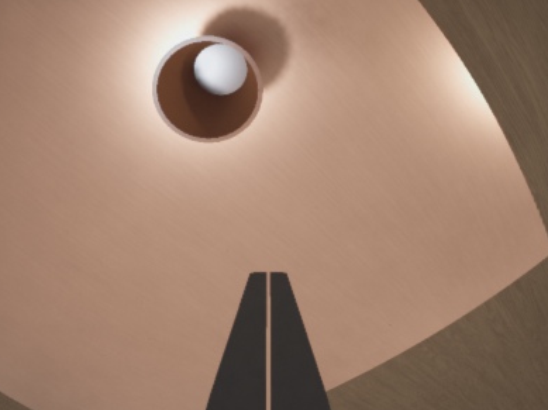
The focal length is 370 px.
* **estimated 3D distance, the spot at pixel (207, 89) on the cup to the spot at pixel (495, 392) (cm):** 272.8
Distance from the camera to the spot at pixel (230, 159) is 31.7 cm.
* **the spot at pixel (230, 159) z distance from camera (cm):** 31.7
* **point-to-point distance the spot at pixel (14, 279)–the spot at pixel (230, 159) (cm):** 34.1
